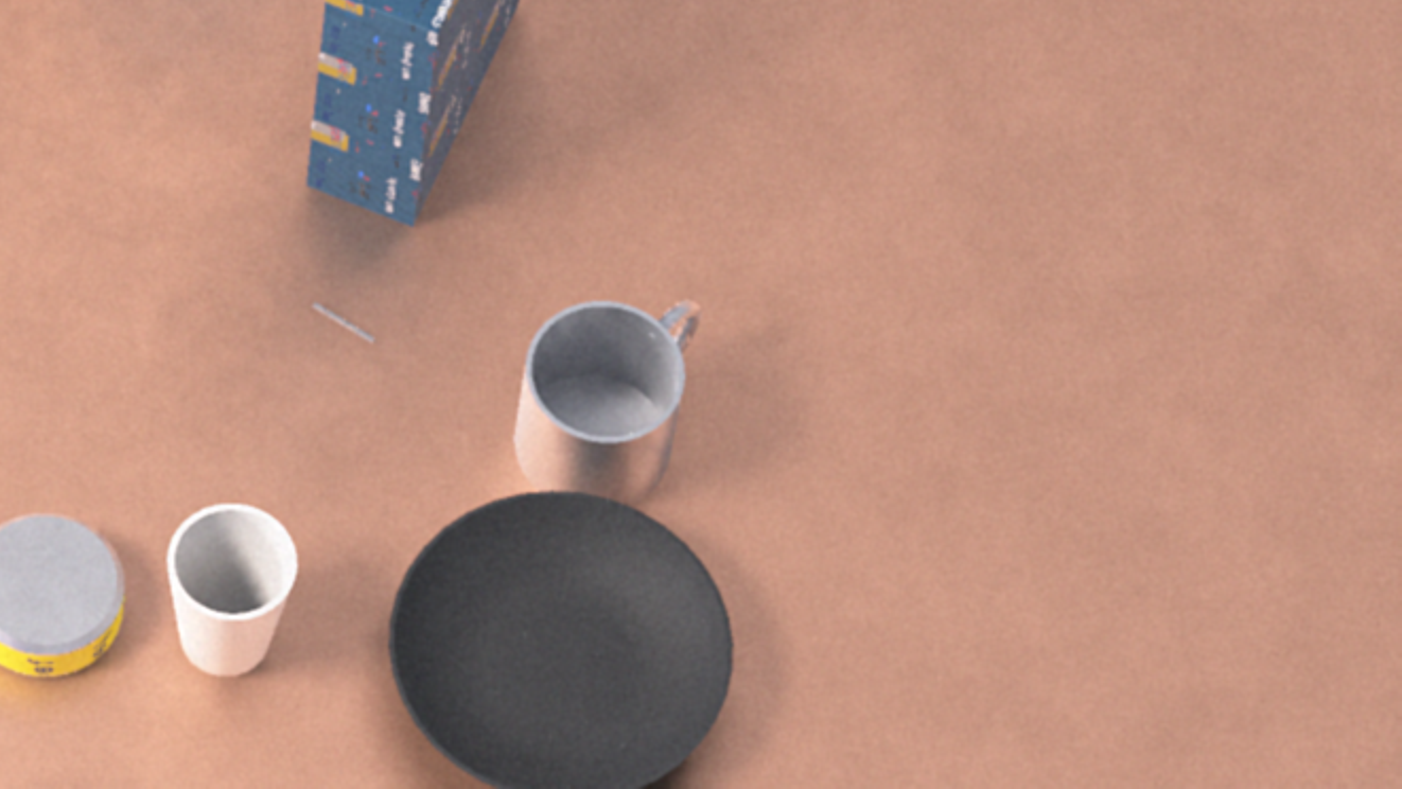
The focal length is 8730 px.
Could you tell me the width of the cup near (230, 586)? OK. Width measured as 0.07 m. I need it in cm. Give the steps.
True size = 7.0 cm (as stated)
No estimate is needed, so the answer is 7.0 cm.
